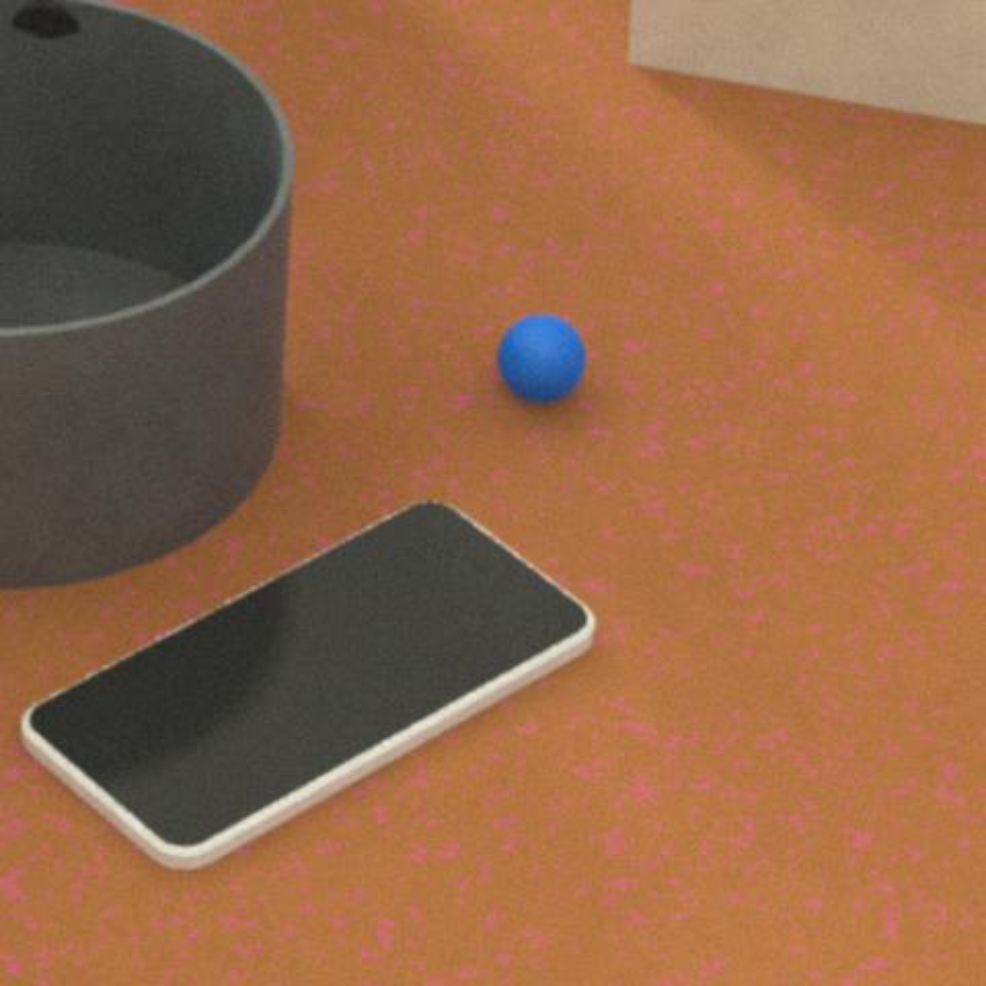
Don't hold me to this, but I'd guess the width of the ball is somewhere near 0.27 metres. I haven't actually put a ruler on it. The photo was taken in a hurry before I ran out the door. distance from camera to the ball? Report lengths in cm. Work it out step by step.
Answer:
Physical size ≈ 2.6 cm
Edges: (498, 358), (584, 358)
Size in the image = 584 − 498 = 86 px
Focal length ≈ 5130 px
Distance = focal length × physical size / size in the image = 5130 × 2.6 / 86 = 155.1 cm
